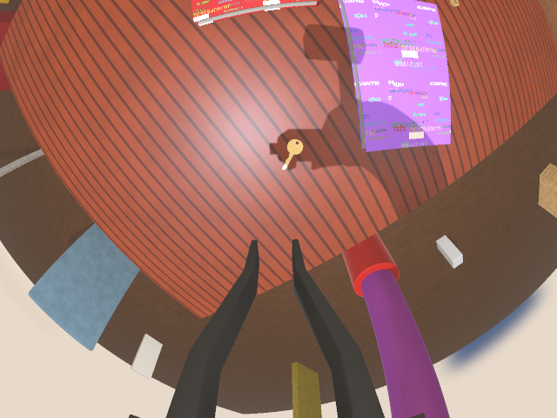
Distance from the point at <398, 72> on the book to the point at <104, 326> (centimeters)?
~163.1 centimeters

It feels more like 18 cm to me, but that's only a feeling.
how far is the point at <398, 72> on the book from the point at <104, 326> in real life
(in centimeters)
~163.1 centimeters

